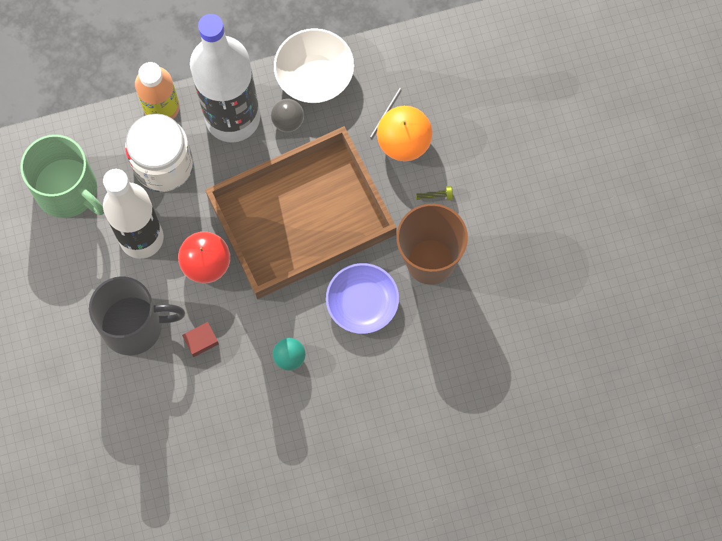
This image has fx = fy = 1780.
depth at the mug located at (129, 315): 2.4 m
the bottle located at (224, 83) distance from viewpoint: 2.2 m
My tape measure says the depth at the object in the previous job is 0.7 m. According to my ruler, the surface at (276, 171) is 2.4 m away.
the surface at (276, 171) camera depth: 2.4 m
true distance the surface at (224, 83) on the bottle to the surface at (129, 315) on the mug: 0.3 m
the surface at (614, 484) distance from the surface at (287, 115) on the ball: 0.6 m
